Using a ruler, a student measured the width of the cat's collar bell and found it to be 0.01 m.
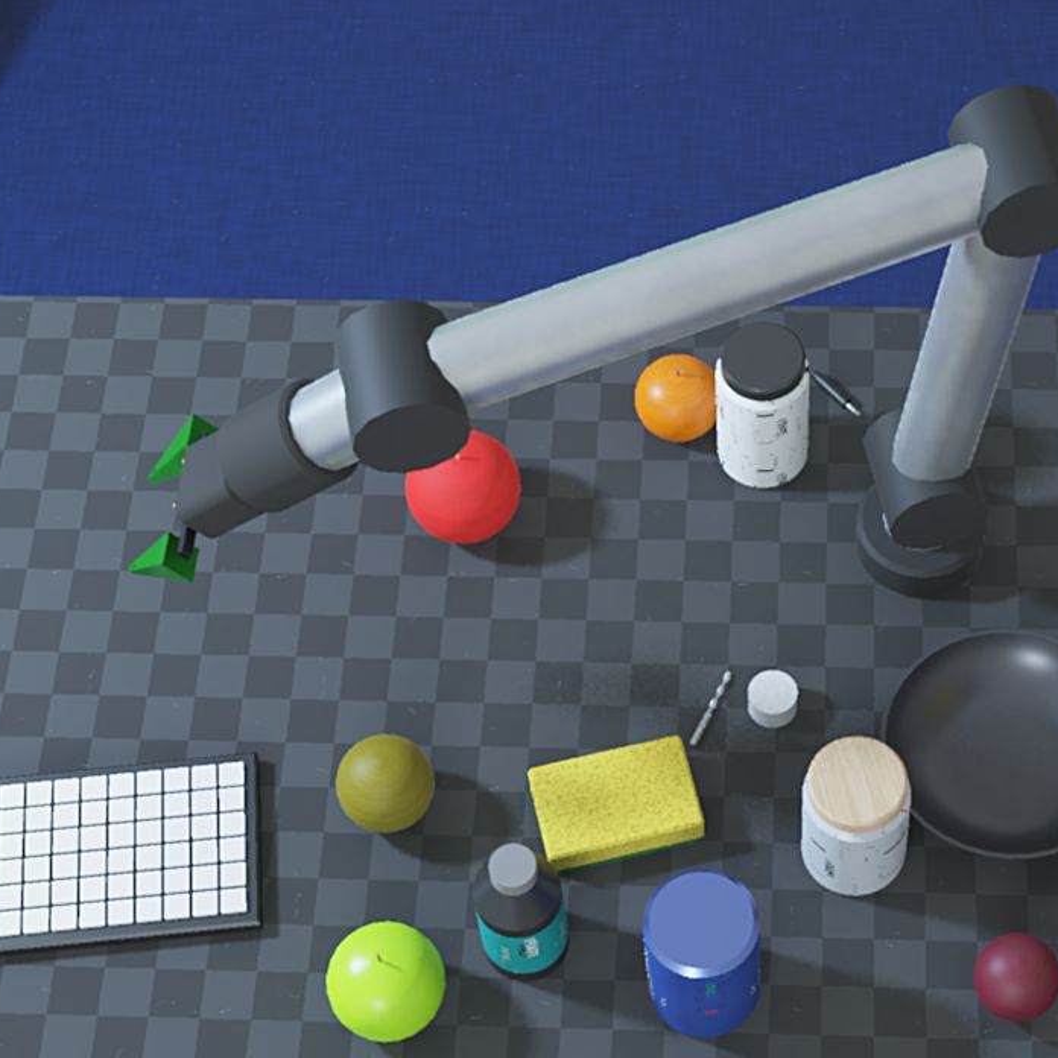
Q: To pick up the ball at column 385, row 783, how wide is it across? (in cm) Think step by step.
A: Distance from the camera ≈ 188.2 cm
Opposite edges: (351, 817), (418, 750)
Apparent size = √((418 - 351)² + (817 - 750)²) = 95 px
Focal length ≈ 2790 px
True size = distance from the camera · apparent size / focal length = 188.2 · 95 / 2790 = 6.4 cm
